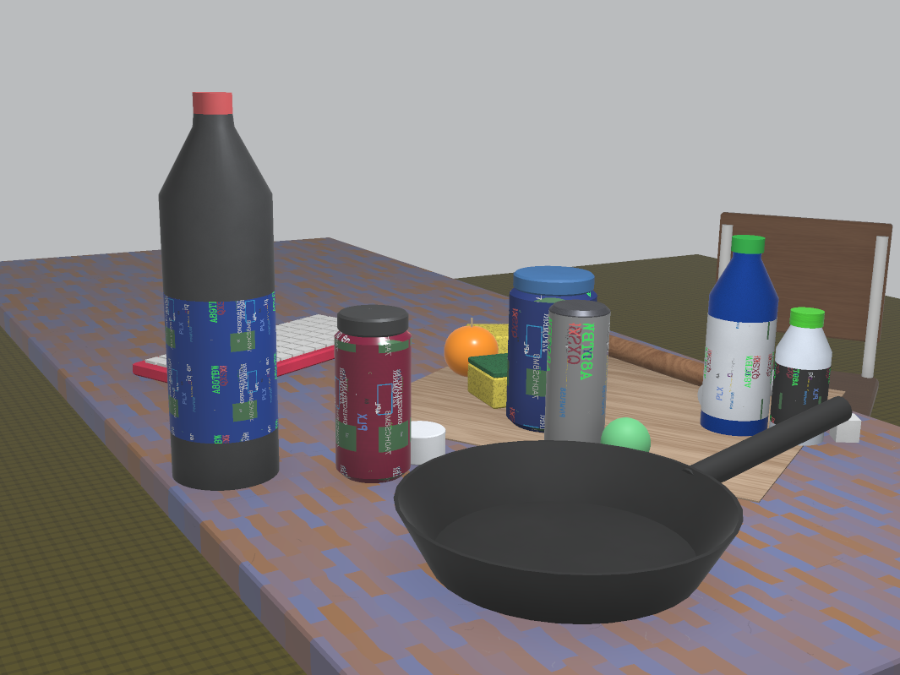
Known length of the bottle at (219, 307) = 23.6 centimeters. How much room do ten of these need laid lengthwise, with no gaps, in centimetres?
236
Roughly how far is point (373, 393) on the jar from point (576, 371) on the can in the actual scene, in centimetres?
13.5
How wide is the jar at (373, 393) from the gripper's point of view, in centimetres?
4.6
